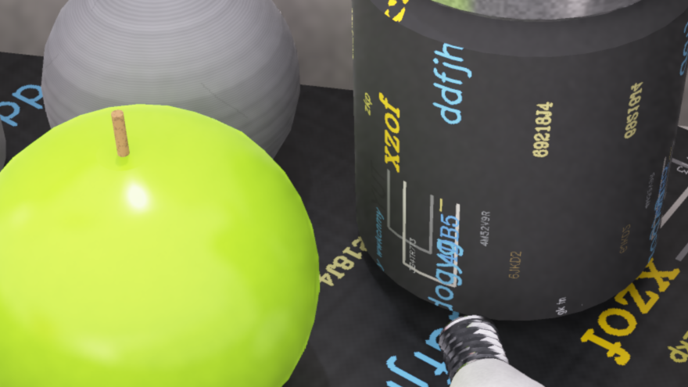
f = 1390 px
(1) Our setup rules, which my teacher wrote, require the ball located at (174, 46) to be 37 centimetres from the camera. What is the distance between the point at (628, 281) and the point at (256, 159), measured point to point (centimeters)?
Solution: About 10 centimetres, straight-line.
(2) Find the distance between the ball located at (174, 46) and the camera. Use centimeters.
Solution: Close to 33 centimetres.
